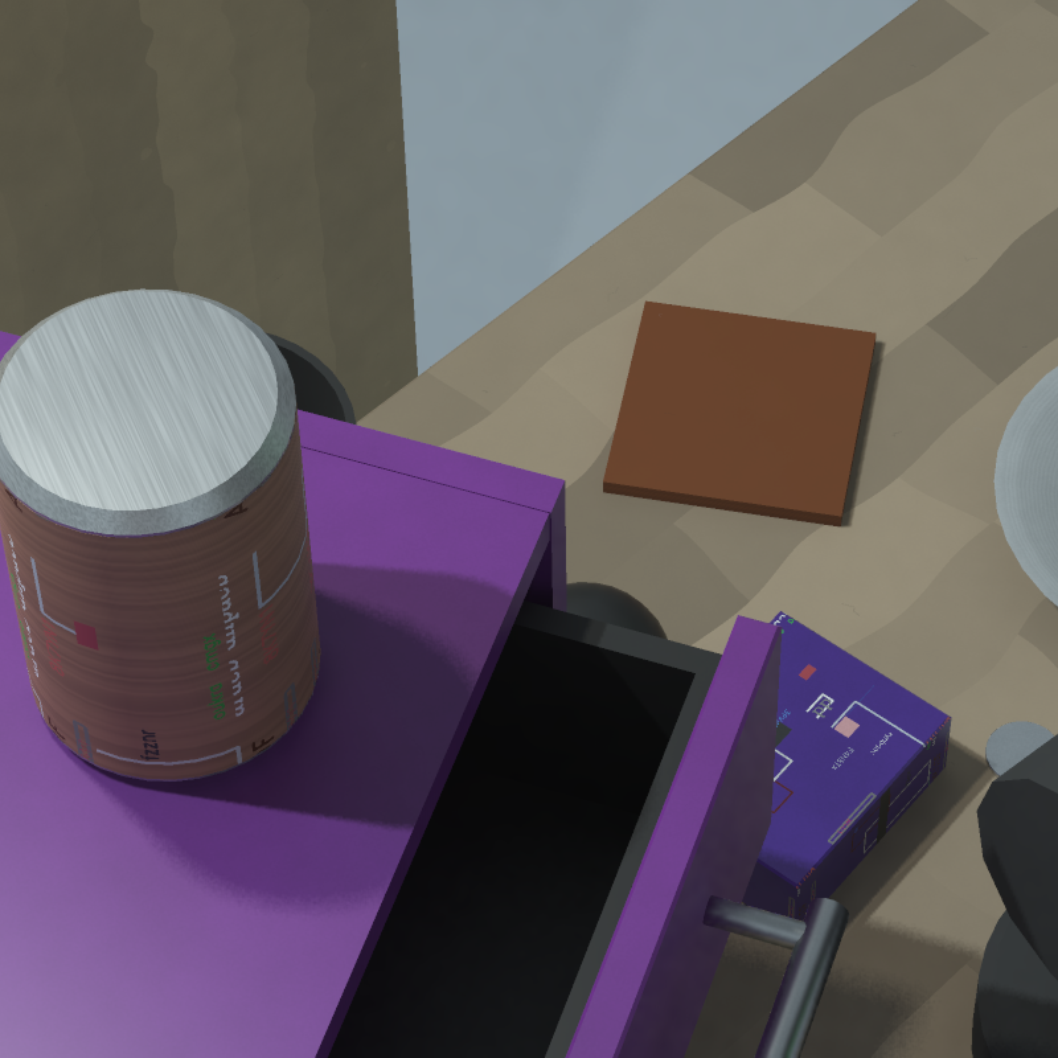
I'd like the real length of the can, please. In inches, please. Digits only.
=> 4.9
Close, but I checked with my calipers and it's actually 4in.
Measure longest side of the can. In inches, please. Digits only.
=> 4
